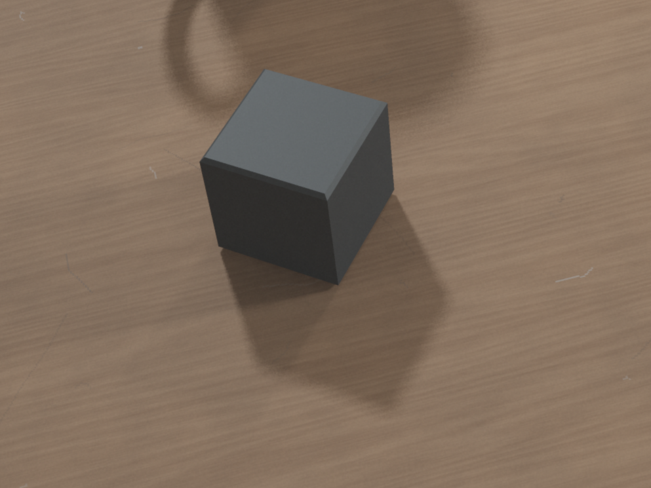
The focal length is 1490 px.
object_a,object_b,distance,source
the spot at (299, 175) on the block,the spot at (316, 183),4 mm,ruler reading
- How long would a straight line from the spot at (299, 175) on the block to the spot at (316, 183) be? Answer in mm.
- 4 mm
